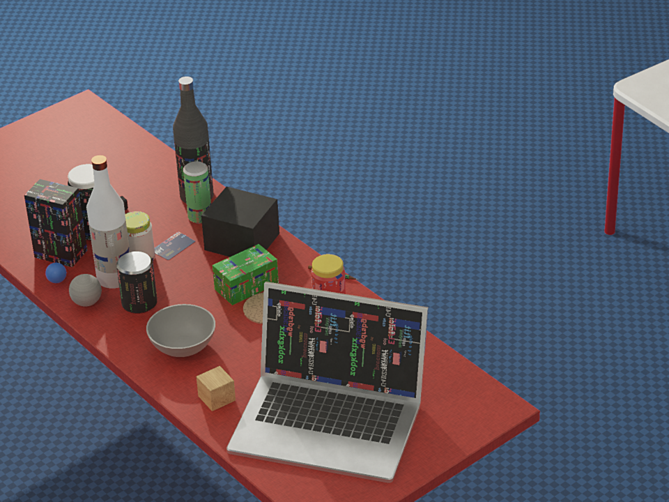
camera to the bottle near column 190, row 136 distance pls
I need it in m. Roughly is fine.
around 3.9 meters
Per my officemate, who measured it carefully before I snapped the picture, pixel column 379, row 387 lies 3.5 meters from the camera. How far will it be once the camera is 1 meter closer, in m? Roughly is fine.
2.5 meters
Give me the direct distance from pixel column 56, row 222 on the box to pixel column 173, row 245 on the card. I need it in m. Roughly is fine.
around 0.3 meters
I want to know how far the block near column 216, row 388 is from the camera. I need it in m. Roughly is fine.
around 3.5 meters
